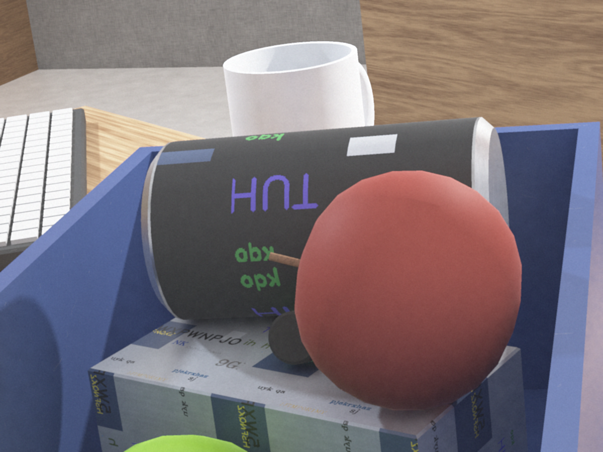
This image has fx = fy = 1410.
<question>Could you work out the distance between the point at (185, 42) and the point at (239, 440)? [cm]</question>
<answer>442.7</answer>
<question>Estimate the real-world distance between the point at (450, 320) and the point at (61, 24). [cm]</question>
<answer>475.7</answer>
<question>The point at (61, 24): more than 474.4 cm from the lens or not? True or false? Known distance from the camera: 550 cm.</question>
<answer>True</answer>
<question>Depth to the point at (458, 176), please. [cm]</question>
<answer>50.9</answer>
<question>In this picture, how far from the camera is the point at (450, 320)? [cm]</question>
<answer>43.3</answer>
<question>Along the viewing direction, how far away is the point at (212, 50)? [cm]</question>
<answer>525.3</answer>
